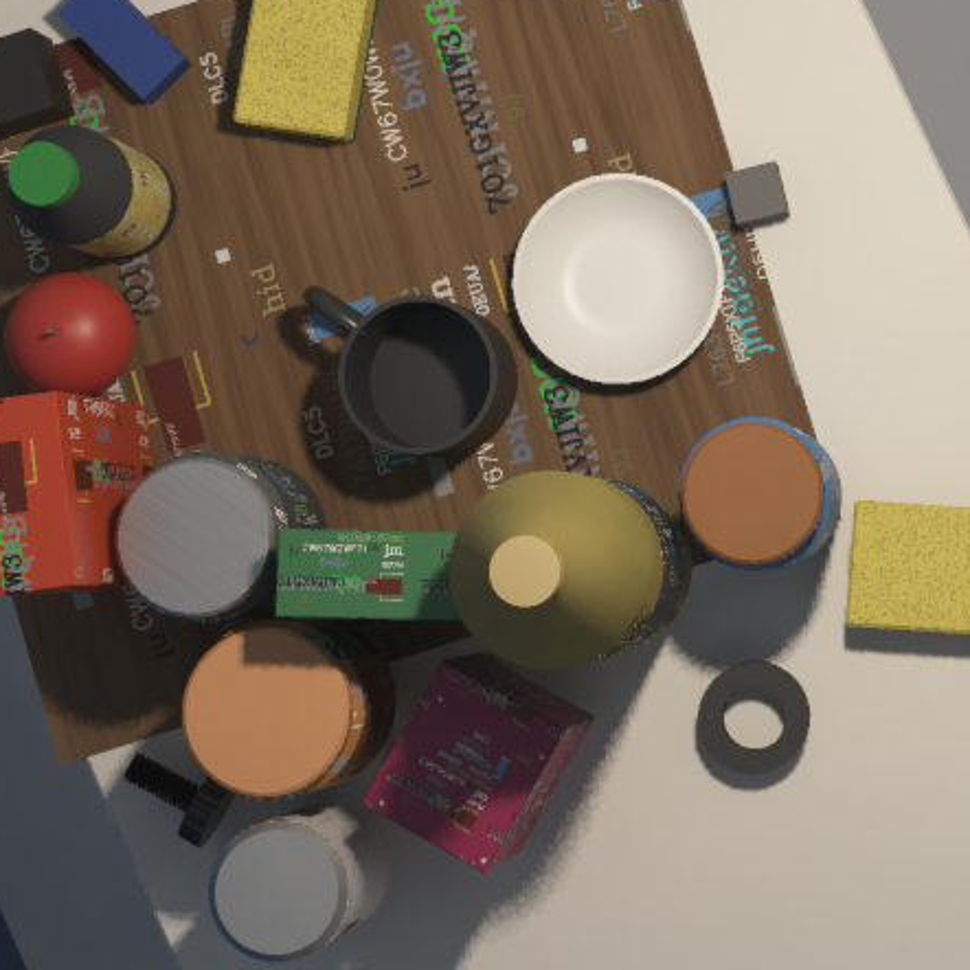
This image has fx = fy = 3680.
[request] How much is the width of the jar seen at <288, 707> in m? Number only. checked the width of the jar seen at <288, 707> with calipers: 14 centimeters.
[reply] 0.14
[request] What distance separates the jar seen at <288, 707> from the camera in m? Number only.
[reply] 2.3
